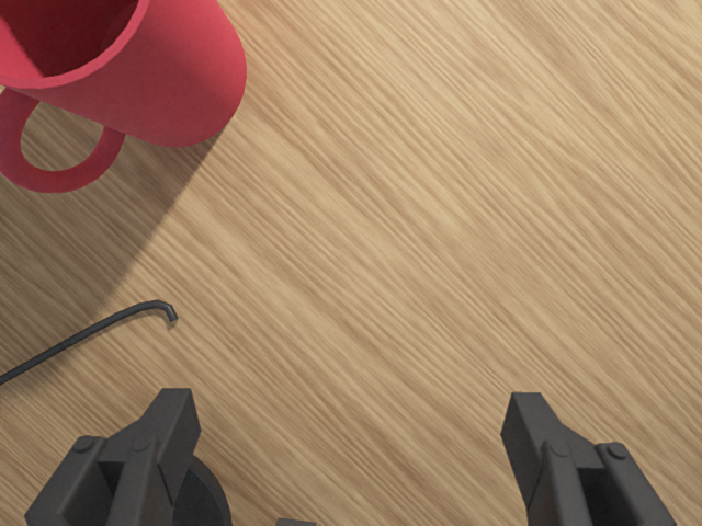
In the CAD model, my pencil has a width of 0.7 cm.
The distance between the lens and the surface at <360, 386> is 24.9 cm.
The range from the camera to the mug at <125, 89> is 15.4 cm.
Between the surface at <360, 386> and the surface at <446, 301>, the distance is 6.8 cm.
